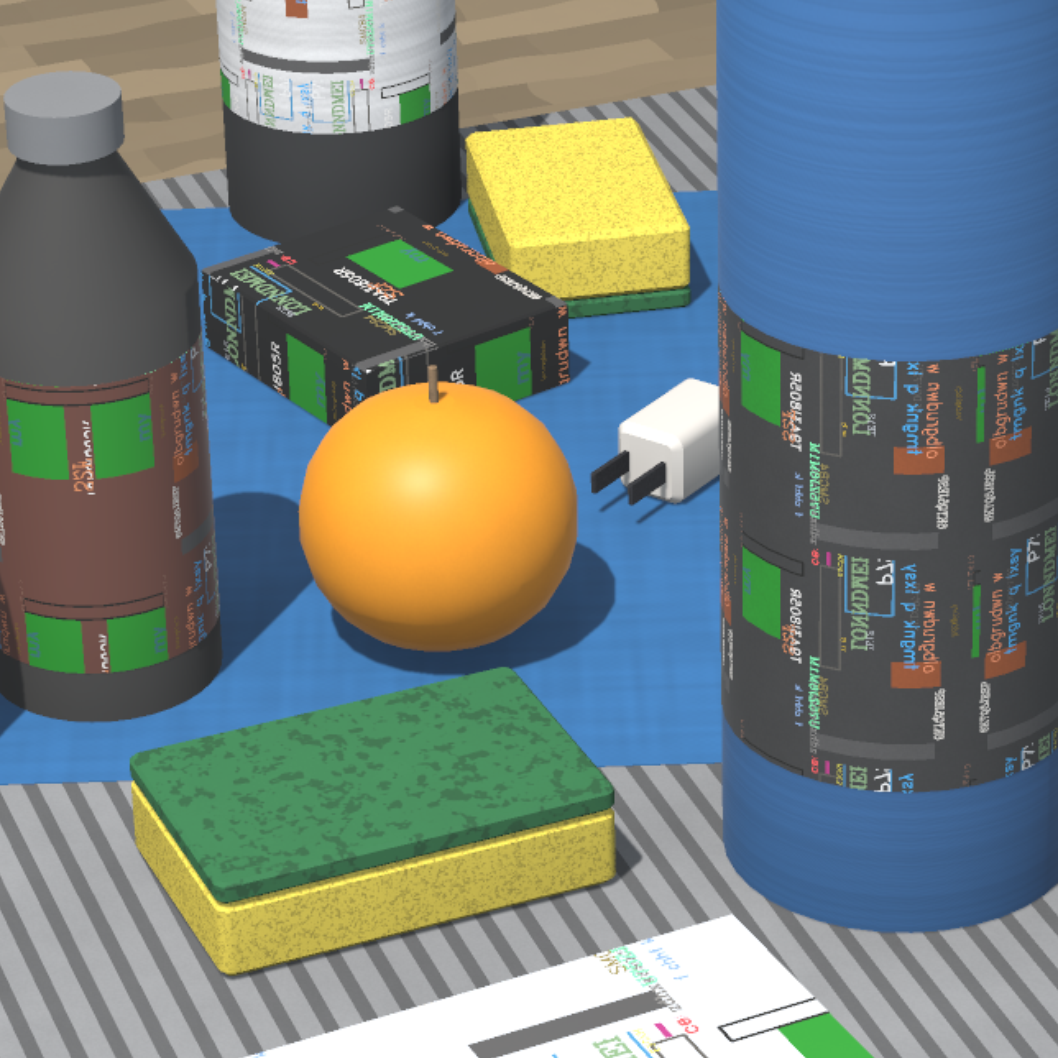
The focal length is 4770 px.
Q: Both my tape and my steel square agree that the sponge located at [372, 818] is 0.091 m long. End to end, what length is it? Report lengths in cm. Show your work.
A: Real size ≈ 9.1 cm (as stated)
Answer: 9.1 cm
